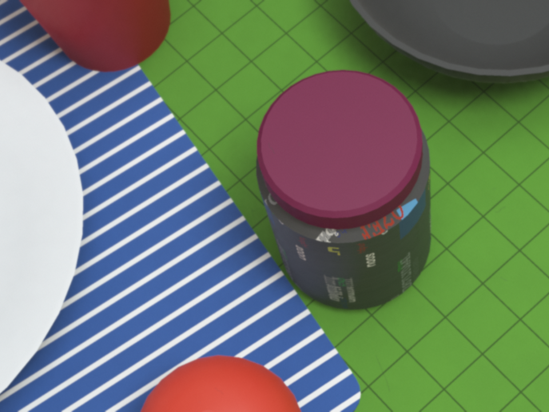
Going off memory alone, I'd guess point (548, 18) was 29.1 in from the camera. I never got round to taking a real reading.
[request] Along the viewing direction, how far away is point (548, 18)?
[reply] 23.1 in
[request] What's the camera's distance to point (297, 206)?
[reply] 17.8 in
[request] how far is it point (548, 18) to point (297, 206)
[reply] 8.2 in
